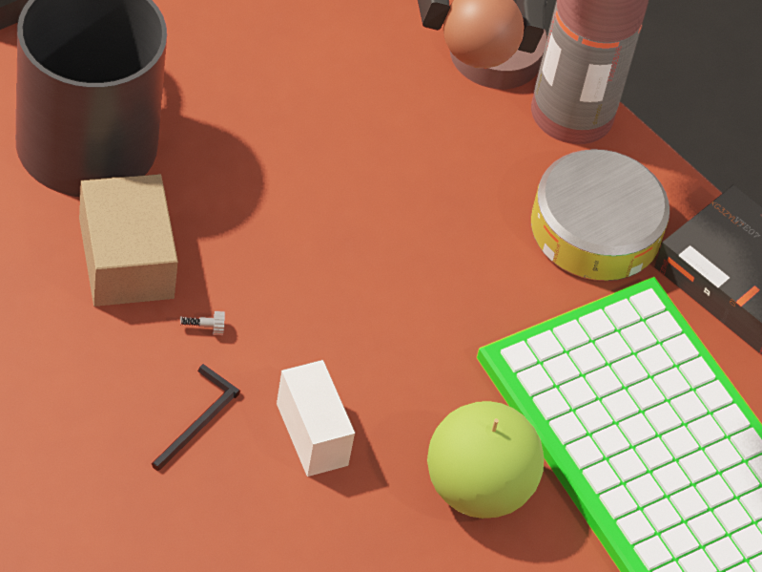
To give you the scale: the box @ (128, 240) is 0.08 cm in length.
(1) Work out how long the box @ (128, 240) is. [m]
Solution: That 0.08 cm doesn't fit this picture. I'd estimate 0.08 m.
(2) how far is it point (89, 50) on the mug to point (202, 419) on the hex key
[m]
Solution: About 0.27 m
